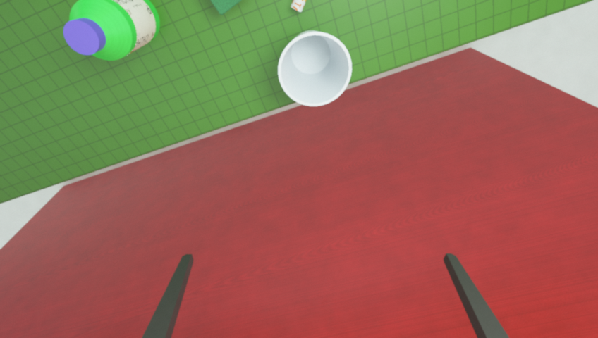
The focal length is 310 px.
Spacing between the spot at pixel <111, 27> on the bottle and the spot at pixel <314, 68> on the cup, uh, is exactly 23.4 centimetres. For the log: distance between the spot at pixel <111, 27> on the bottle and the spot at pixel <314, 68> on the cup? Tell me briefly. Straight line: 23.4 centimetres.
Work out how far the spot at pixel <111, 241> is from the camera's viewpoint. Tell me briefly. 94.3 centimetres from the camera.
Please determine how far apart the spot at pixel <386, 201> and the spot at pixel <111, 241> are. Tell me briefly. Straight line: 81.1 centimetres.
